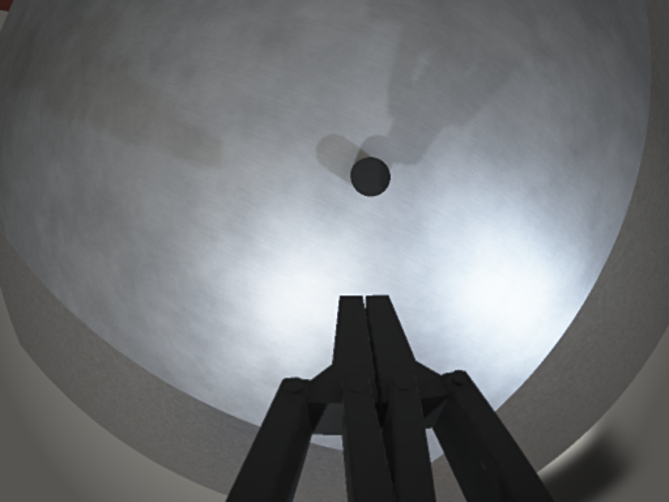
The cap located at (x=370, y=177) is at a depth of 16 cm.
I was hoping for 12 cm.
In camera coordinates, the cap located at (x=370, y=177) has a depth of 16 cm.
